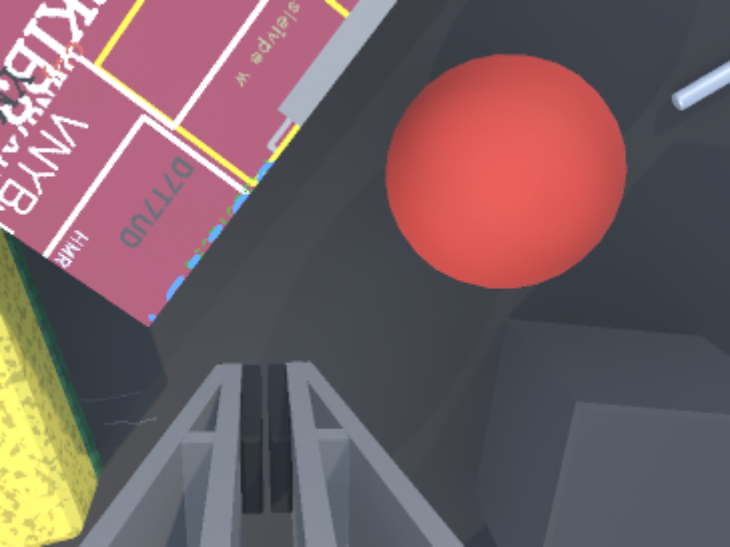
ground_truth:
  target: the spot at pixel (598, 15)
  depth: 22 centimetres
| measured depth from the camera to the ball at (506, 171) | 17.5 centimetres |
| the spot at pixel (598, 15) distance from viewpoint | 22 centimetres |
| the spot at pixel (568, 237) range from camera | 18.3 centimetres |
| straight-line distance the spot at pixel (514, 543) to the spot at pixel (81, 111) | 14.6 centimetres |
